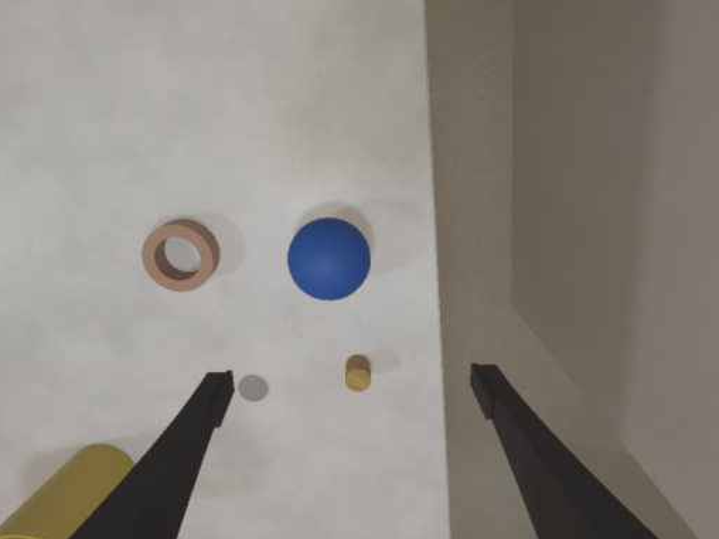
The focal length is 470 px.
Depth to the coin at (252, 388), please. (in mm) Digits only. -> 380
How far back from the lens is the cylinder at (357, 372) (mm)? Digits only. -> 352
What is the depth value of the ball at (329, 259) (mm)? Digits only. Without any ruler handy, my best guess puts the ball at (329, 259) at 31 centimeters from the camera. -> 288
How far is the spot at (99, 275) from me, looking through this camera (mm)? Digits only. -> 349
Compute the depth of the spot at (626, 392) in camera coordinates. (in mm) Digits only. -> 723
